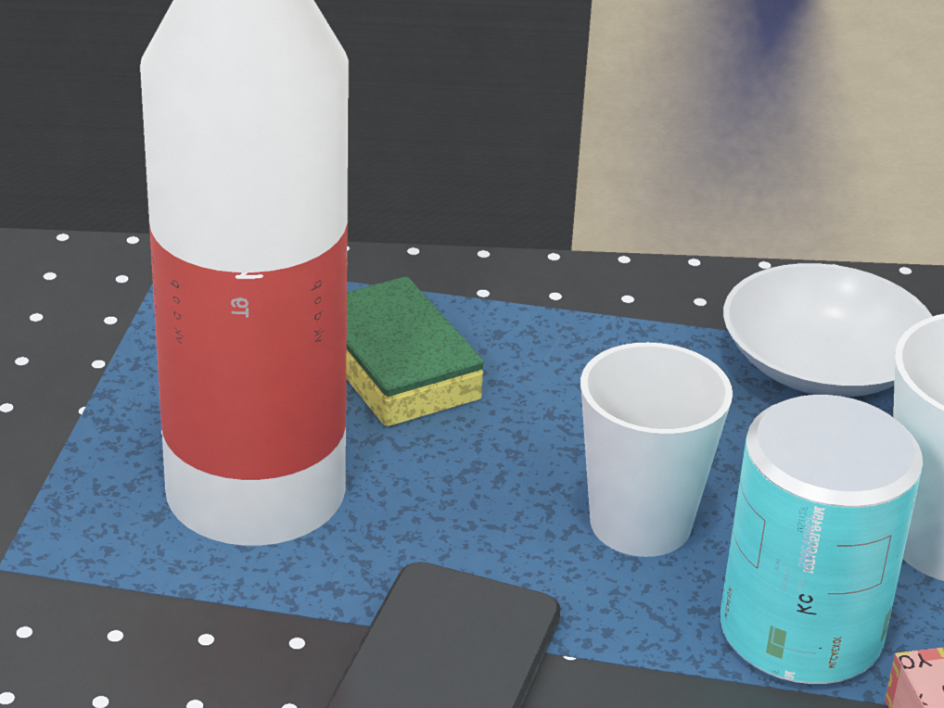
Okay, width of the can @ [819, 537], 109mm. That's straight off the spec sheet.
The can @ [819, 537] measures 109mm across.
